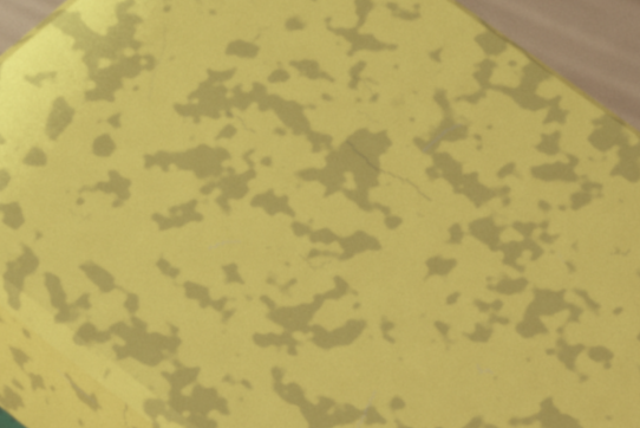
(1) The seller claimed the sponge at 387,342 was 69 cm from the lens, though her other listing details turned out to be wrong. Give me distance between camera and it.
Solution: 53 cm or so.
